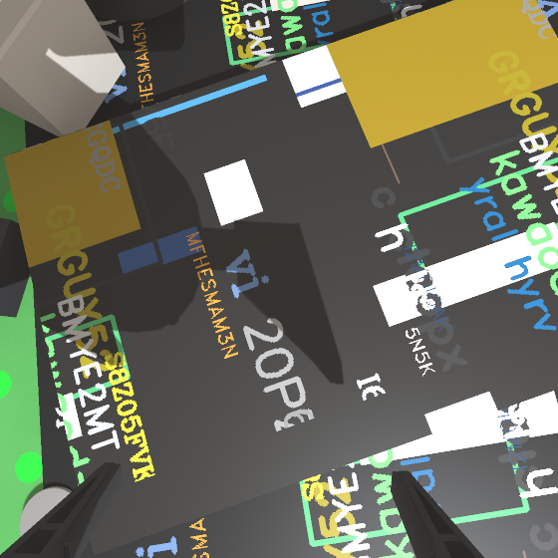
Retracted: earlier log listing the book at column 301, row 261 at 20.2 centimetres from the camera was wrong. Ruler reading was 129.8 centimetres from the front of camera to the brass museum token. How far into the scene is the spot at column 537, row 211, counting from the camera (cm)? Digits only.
14.9
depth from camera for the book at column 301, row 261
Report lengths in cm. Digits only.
15
